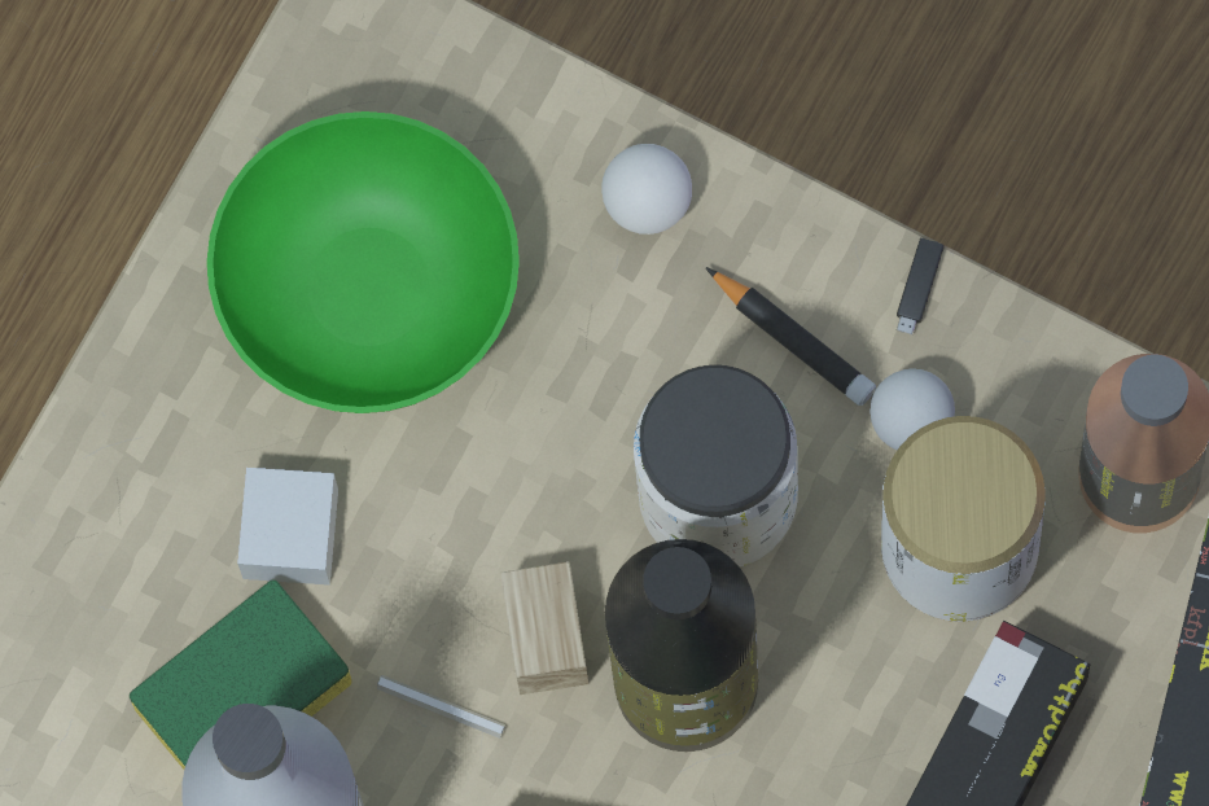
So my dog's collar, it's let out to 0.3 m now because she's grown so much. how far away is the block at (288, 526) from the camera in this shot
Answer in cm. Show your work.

True size ≈ 4.3 cm
Edges: (241, 522), (333, 530)
Size in pixels = √((333 − 241)² + (530 − 522)²) = 92 px
Focal length ≈ 7290 px
Depth = focal length × true size / size in pixels = 7290 × 4.3 / 92 = 340.7 cm
